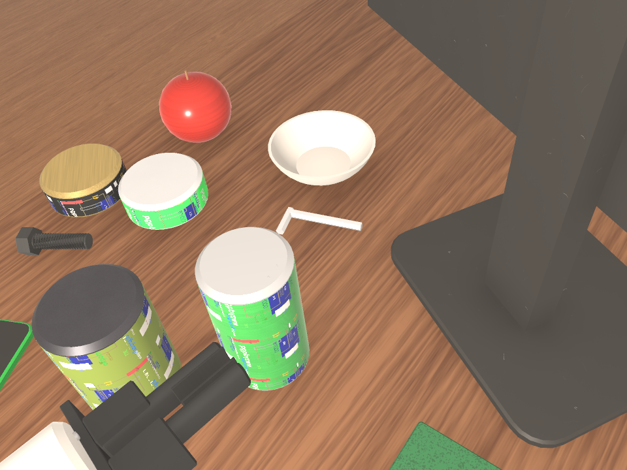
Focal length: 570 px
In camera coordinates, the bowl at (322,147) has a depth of 63 cm.
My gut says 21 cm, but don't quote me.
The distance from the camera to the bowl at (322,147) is 63 cm.
